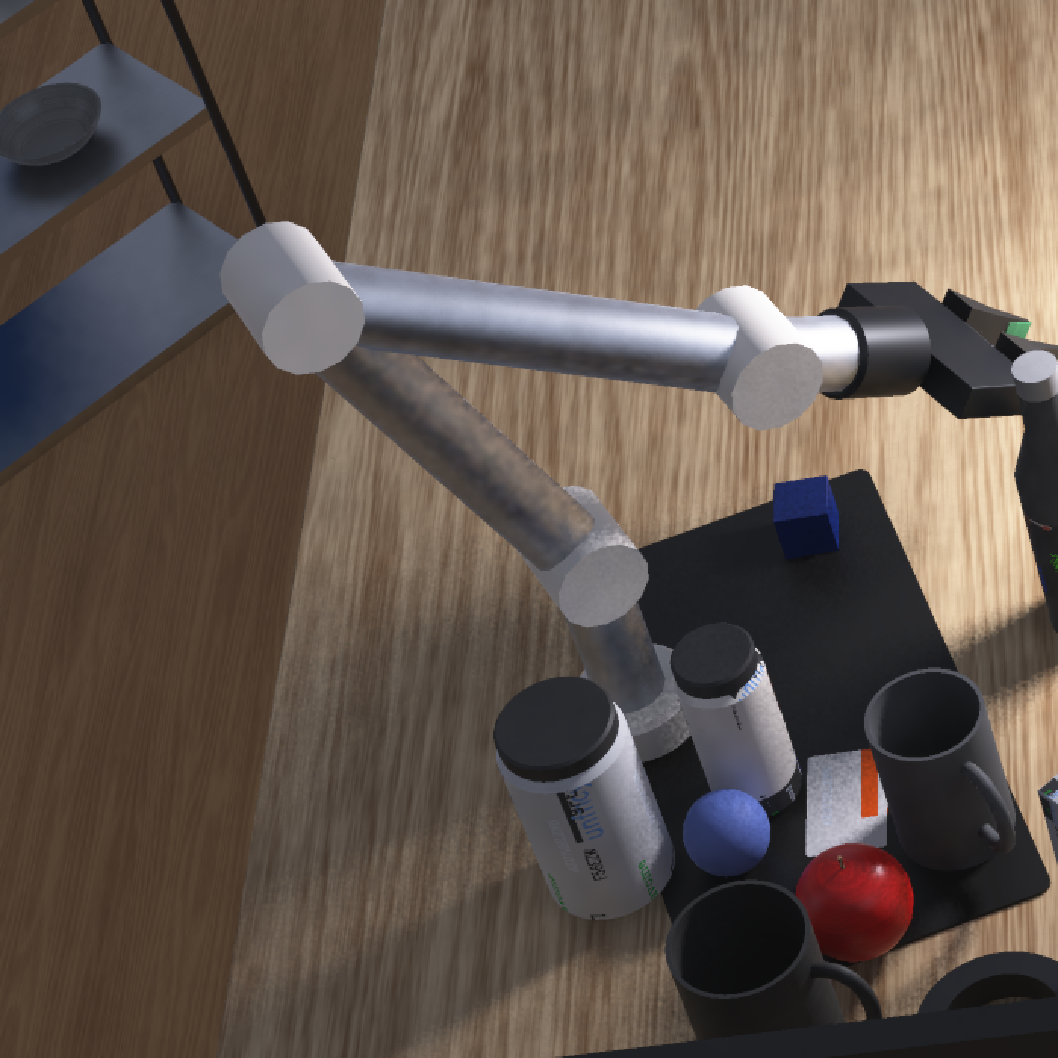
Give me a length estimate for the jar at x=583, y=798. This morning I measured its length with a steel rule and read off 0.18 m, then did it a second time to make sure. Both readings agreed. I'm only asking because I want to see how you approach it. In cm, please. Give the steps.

Actual size ≈ 18.0 cm (given)
There's nothing to calculate: the length is 18.0 cm.
